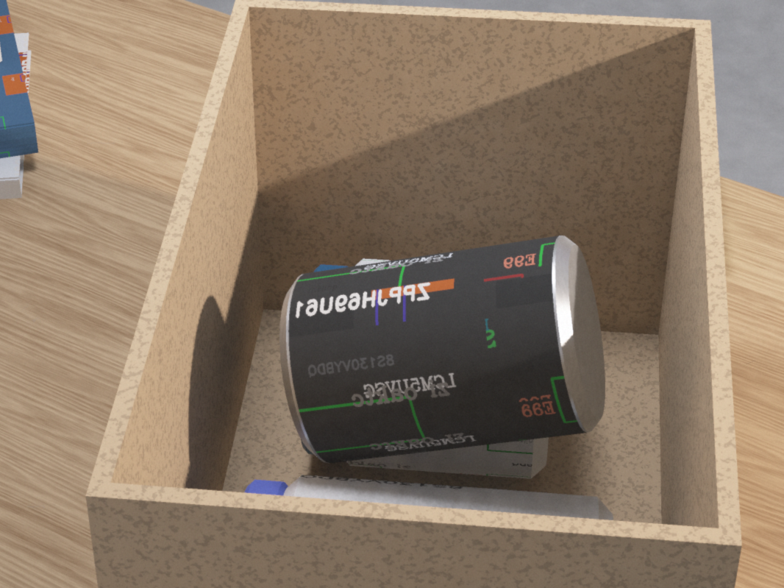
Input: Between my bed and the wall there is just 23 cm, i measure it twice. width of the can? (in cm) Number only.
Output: 7
